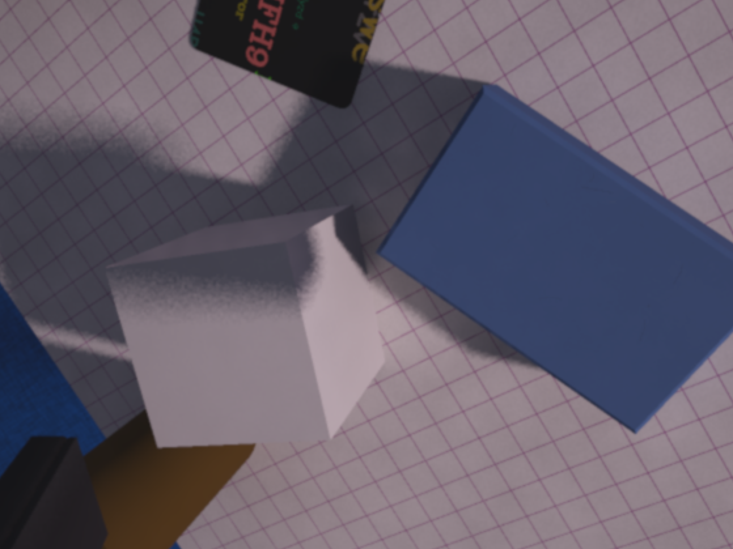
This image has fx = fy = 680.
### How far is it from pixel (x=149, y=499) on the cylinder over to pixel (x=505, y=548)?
0.117 meters.

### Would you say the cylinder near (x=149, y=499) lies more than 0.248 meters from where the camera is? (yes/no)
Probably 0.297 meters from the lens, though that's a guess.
No.

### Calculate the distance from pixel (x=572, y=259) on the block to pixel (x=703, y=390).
0.066 meters.

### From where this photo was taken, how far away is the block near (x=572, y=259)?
0.166 meters.

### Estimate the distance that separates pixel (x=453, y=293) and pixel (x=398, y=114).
0.057 meters.

